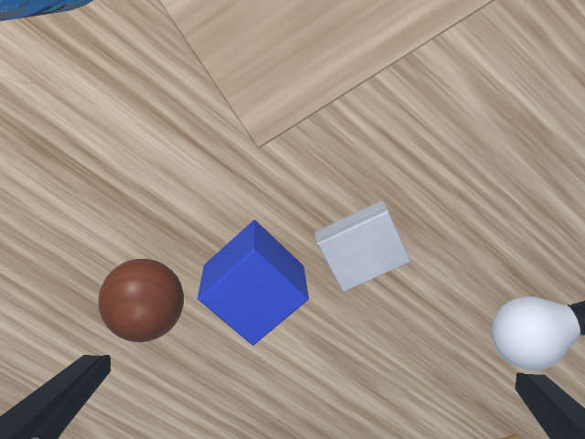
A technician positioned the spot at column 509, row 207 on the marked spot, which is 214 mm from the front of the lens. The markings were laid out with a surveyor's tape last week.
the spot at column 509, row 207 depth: 214 mm
